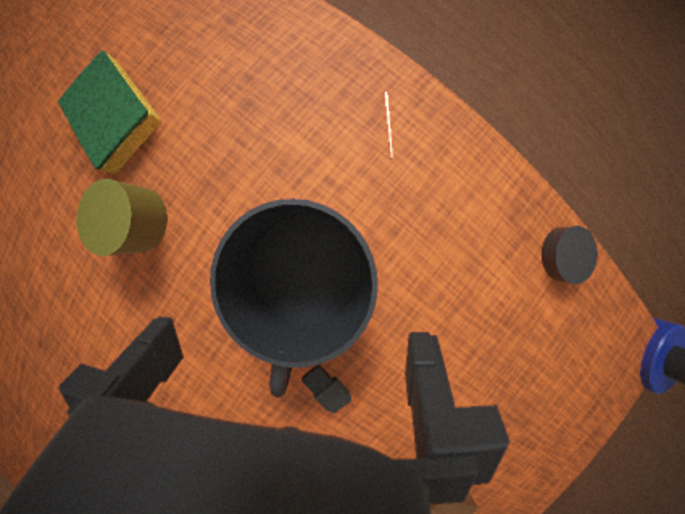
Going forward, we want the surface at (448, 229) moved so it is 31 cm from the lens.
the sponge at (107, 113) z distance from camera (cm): 22.3
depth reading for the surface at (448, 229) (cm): 26.5
